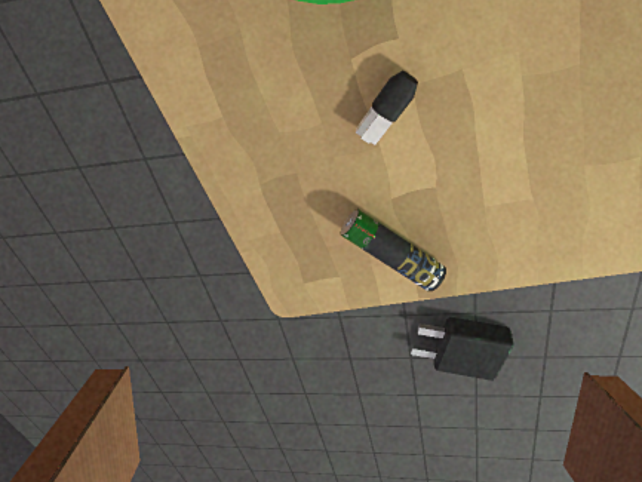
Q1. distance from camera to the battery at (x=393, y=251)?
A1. Roughly 27.8 centimeters.

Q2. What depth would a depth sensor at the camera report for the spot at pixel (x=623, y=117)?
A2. Roughly 23.1 centimeters.

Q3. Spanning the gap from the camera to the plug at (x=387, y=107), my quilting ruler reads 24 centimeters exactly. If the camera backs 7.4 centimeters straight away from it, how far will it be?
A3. 31.4 centimeters.

